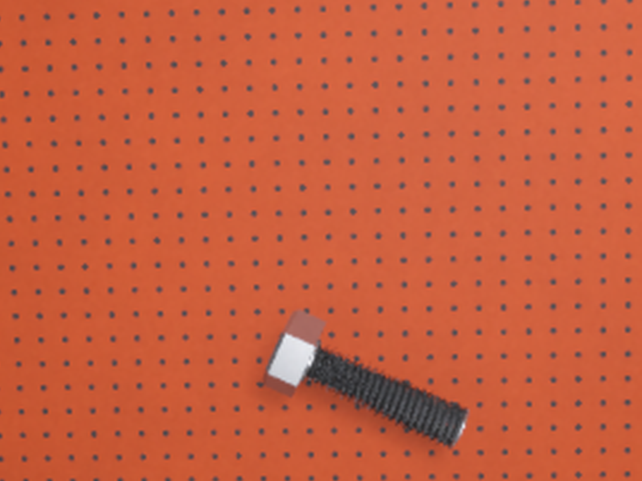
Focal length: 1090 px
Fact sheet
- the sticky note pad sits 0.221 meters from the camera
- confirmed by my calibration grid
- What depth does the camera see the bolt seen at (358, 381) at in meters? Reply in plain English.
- Maybe 0.362 meters.
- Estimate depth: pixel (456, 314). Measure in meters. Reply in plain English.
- Pixel (456, 314) sits about 0.376 meters away.
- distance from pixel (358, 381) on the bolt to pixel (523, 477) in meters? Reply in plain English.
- About 0.071 meters, straight-line.
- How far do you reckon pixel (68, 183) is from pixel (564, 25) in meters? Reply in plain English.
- Roughly 0.177 meters.
